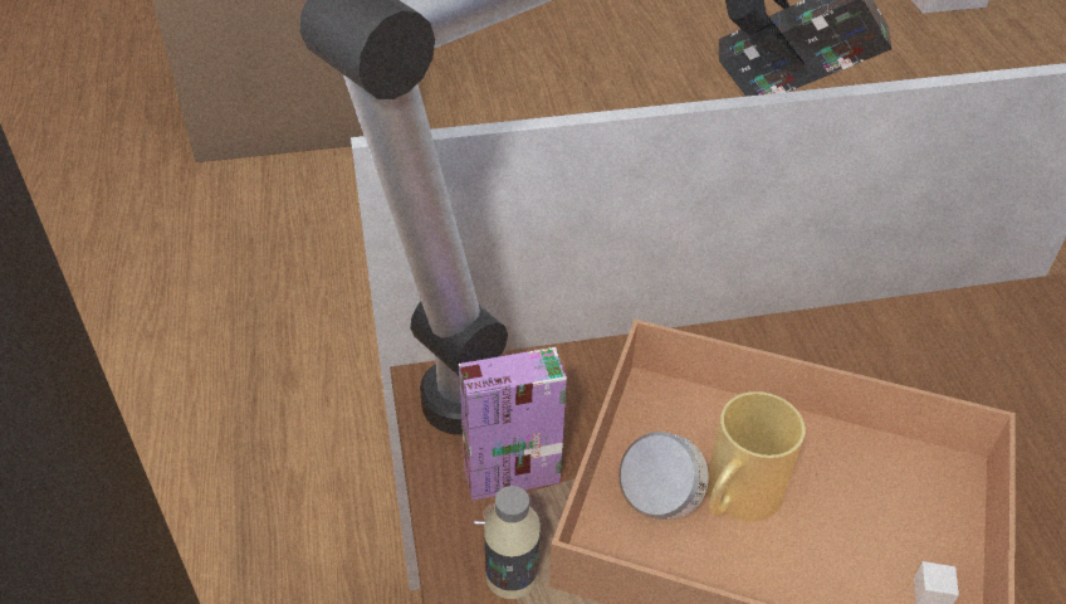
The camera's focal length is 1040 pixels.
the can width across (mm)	89
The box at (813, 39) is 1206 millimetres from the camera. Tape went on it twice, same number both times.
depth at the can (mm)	1016
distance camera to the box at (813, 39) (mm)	1206
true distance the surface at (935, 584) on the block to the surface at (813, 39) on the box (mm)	618
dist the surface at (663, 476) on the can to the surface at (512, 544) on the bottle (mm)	181
